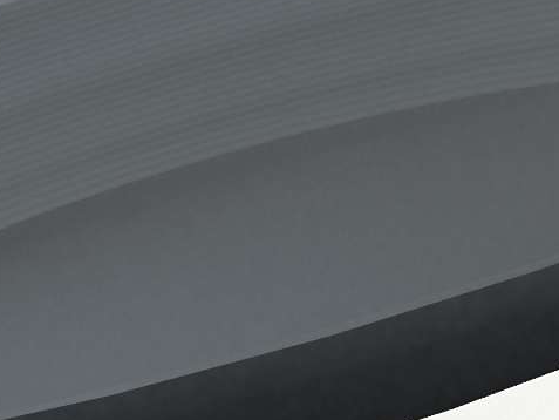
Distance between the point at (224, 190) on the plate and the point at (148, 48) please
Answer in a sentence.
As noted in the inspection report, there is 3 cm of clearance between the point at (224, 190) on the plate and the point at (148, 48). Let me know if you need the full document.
It comes to 3 cm.
